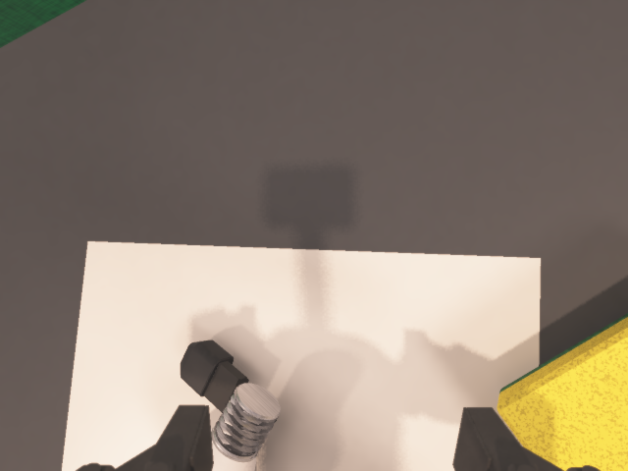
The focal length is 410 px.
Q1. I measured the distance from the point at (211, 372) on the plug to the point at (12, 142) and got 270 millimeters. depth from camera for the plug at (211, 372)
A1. 196 millimeters.

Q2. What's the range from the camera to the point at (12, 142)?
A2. The camera is 326 millimeters from the point at (12, 142).

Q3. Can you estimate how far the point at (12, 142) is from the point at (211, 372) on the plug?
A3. 270 millimeters

